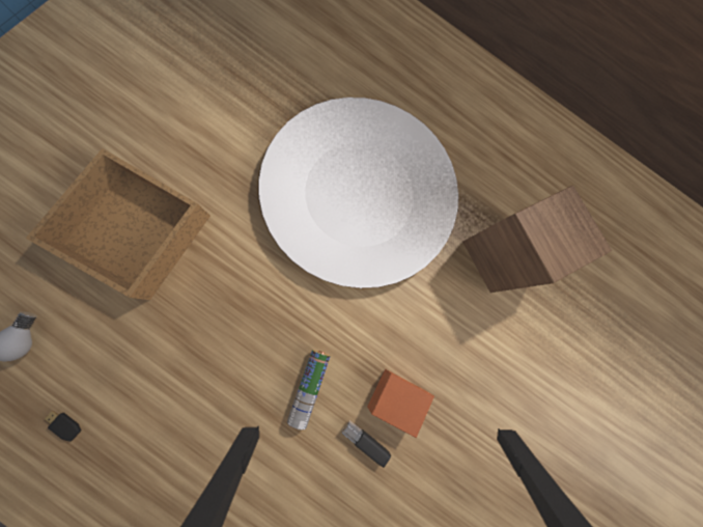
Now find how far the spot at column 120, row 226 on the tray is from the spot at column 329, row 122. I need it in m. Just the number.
0.226
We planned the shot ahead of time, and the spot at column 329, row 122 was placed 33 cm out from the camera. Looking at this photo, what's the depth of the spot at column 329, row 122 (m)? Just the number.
0.33
